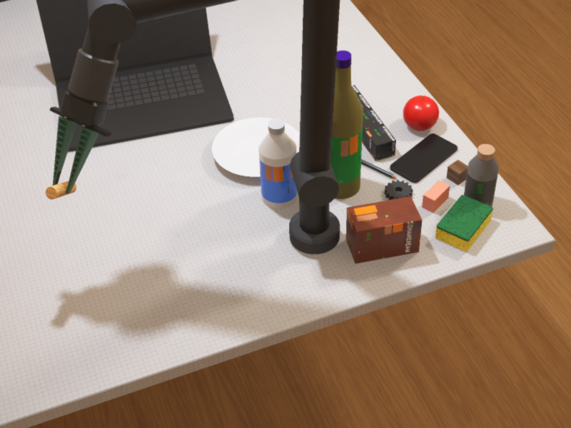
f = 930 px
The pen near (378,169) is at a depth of 181 cm.
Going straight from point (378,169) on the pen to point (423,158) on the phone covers 10 cm.
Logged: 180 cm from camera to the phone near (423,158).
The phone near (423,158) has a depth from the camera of 180 cm.
